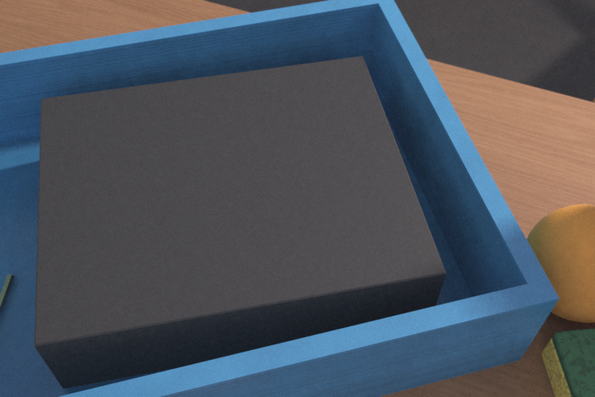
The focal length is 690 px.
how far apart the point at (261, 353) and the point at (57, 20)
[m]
~0.395 metres.
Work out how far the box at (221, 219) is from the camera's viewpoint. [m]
~0.398 metres.
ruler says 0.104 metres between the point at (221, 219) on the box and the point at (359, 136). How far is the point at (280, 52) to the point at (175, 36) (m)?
~0.078 metres.
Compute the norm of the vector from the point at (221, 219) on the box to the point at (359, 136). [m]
0.104 metres.
